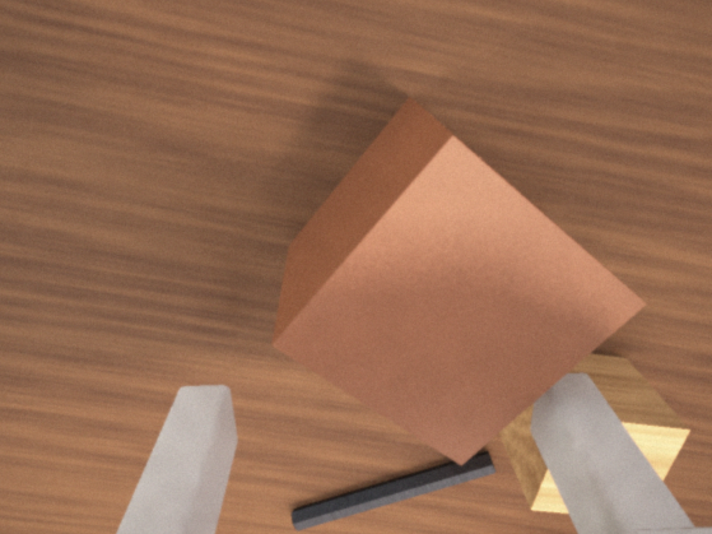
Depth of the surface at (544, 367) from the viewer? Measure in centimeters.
about 9.9 cm

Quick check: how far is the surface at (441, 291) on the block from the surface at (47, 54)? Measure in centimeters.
about 9.9 cm

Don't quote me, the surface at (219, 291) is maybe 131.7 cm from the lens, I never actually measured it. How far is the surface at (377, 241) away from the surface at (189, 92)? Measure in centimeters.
about 6.4 cm

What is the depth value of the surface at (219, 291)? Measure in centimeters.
about 14.2 cm

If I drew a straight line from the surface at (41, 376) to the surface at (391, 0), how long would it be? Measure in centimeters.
about 13.5 cm

